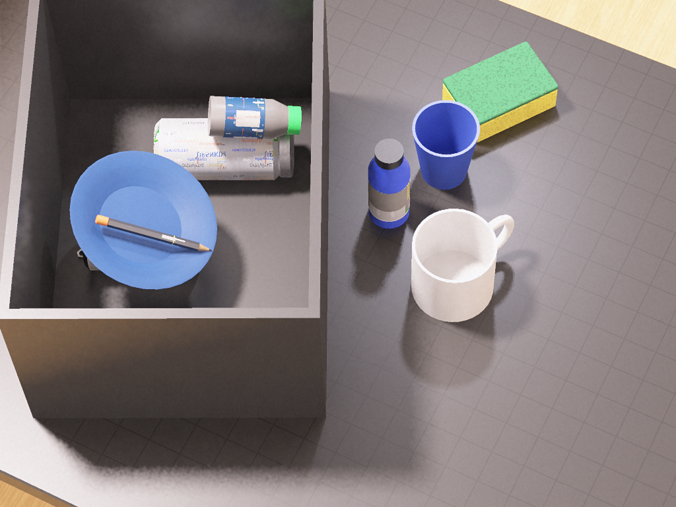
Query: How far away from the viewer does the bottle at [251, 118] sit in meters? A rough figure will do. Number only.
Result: 2.1
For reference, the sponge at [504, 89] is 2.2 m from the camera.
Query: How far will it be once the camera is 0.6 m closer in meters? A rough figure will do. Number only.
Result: 1.6
